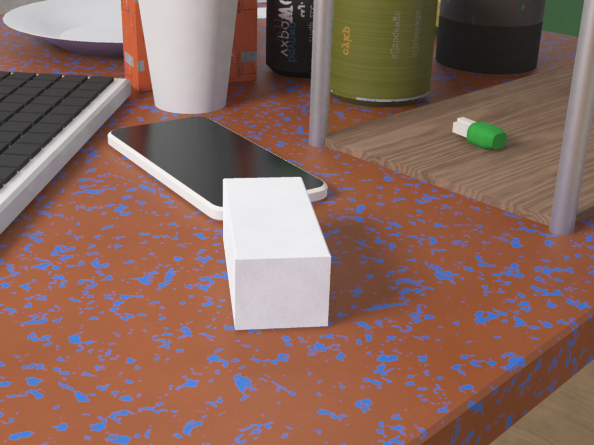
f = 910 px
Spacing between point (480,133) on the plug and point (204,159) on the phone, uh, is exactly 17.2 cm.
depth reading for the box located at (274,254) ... 35.6 cm
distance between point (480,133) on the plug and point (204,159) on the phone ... 17.2 cm
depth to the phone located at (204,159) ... 52.5 cm
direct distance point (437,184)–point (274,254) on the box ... 19 cm
